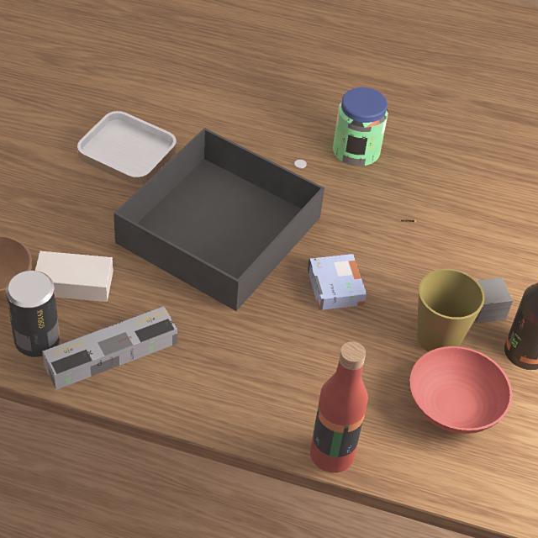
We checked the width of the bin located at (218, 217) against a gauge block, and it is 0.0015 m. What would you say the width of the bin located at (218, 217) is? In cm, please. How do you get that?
0.0015 m can't be right, so I'll go by the picture.
Distance ≈ 179.1 cm
Opposite edges: (152, 177), (287, 253)
Apparent size = √((287 - 152)² + (253 - 177)²) = 155 px
Focal length ≈ 1160 px
Real size = distance · apparent size / focal length = 179.1 · 155 / 1160 = 23.9 cm
